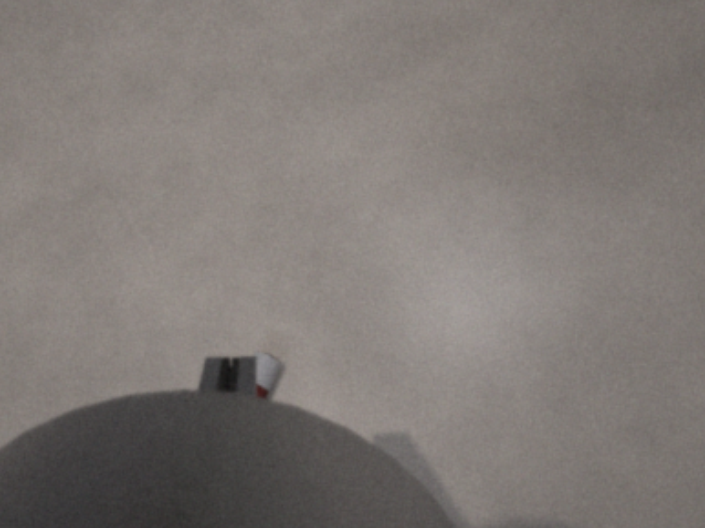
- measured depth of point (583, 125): 12.7 inches
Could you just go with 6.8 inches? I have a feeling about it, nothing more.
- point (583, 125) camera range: 12.7 inches
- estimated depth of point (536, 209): 12.1 inches
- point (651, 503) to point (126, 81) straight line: 14.5 inches
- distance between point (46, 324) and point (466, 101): 10.7 inches
